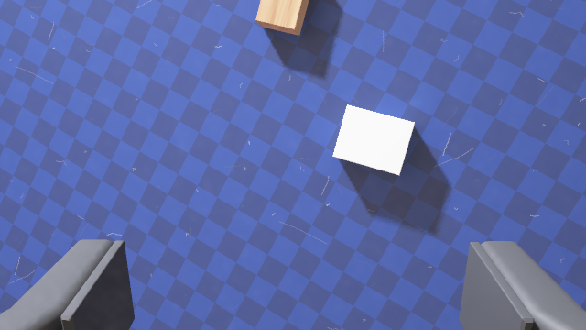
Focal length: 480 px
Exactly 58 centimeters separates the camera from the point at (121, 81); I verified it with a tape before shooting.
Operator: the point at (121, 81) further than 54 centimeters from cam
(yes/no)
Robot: Yes.
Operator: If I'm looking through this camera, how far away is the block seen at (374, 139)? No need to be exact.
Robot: 49 centimeters.
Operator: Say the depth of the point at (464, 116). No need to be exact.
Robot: 51 centimeters.
